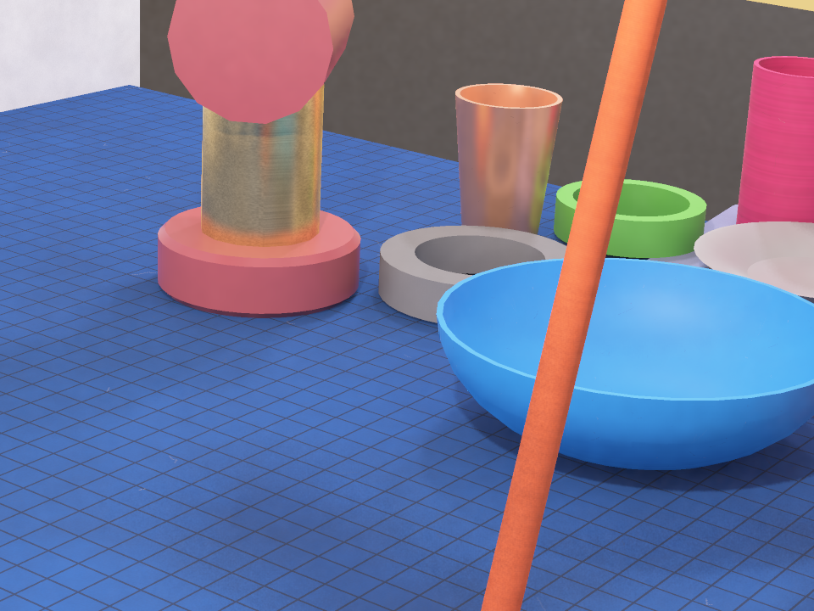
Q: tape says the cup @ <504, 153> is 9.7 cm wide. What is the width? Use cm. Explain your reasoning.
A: Real span = 9.7 cm, as given
No estimate is needed, so the answer is 9.7 cm.
